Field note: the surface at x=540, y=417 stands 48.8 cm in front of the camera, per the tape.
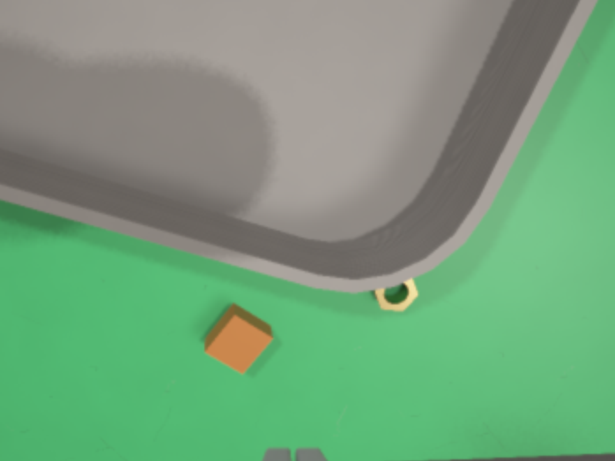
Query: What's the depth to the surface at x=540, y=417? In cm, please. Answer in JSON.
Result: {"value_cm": 48.8}
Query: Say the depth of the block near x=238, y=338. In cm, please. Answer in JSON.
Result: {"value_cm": 40.7}
